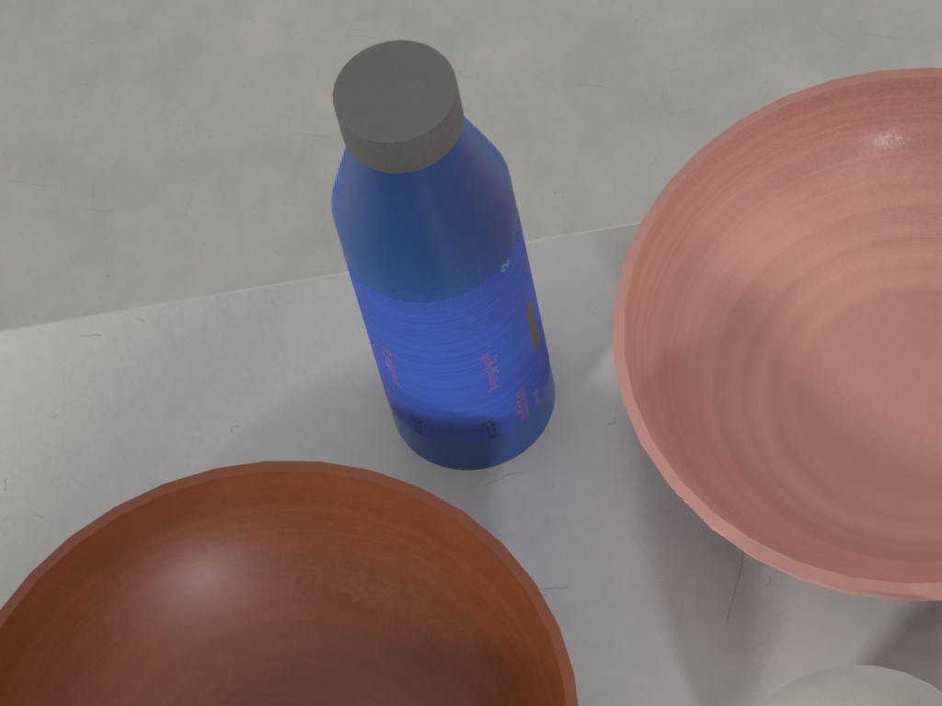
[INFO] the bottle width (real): 1.8 inches.
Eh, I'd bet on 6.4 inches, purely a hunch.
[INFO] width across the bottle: 1.8 inches.
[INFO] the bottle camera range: 31.5 inches.
